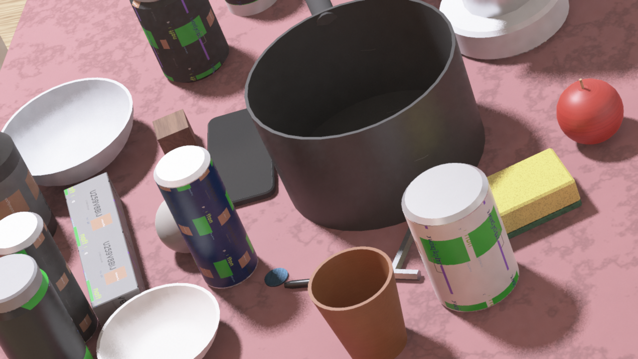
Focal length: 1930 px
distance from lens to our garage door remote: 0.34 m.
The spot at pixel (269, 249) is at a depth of 1.77 m.
